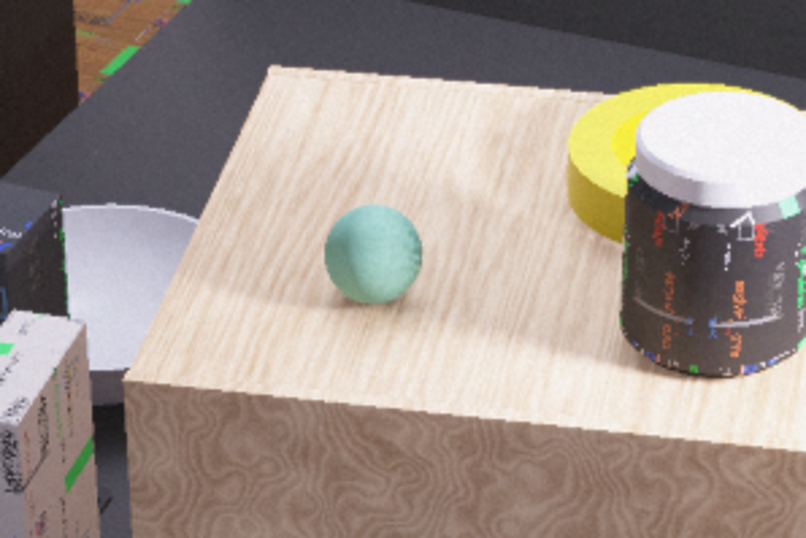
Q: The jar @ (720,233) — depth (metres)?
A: 1.41
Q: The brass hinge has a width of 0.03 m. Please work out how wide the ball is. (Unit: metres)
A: 0.04
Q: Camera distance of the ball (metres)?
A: 1.48
